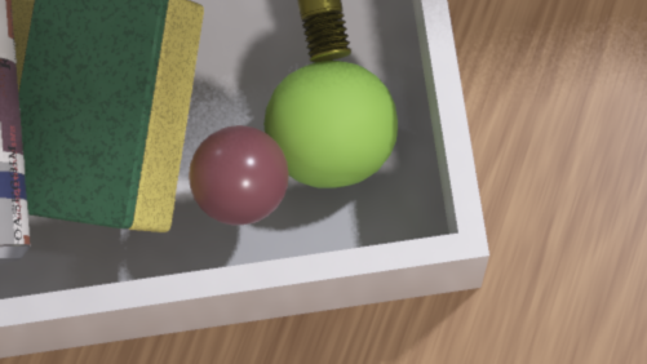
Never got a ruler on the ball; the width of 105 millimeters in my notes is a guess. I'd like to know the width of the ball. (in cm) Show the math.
Distance ≈ 57.3 cm
Endpoints: (194, 197), (283, 153)
Size in the image = √((283 - 194)² + (197 - 153)²) = 99 px
Focal length ≈ 1350 px
Physical size = distance · size in the image / focal length = 57.3 · 99 / 1350 = 4.2 cm
